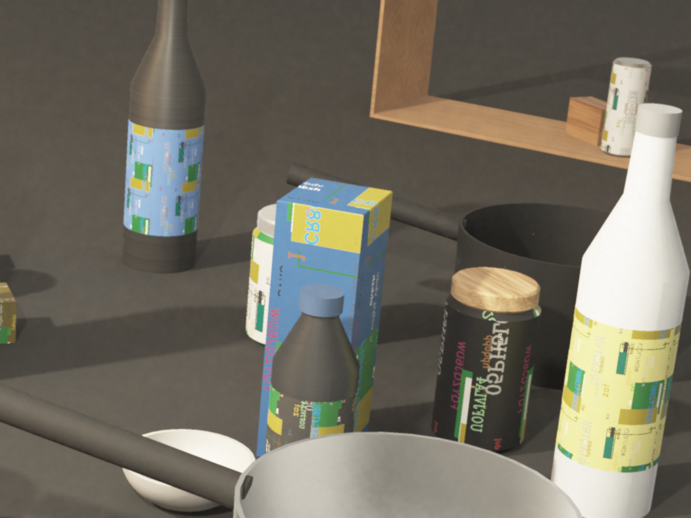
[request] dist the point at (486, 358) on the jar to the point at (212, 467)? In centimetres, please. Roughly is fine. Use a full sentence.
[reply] As the crow flies, the point at (486, 358) on the jar to the point at (212, 467) is 36 centimetres.
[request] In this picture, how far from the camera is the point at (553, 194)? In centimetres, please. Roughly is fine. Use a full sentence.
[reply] The camera sees the point at (553, 194) at a depth of 202 centimetres.
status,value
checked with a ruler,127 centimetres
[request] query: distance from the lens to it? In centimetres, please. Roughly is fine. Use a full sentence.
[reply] The range from the camera to the point at (553, 194) is 127 centimetres.
